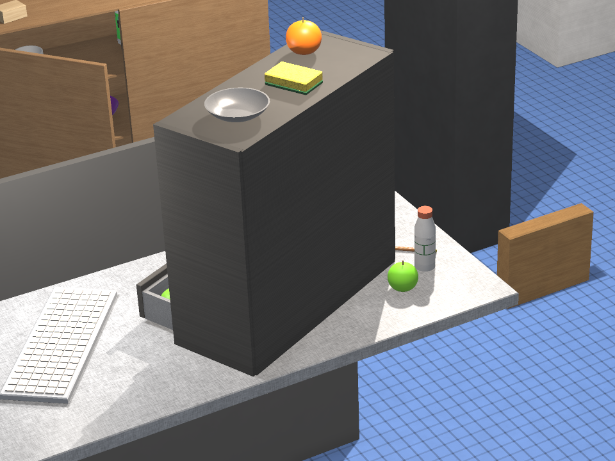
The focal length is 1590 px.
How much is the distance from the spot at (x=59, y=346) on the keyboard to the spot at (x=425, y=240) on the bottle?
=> 0.76 metres
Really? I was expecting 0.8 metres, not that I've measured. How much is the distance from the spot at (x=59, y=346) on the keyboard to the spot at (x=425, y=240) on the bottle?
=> 0.76 metres
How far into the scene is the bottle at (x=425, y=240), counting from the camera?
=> 3.21 metres
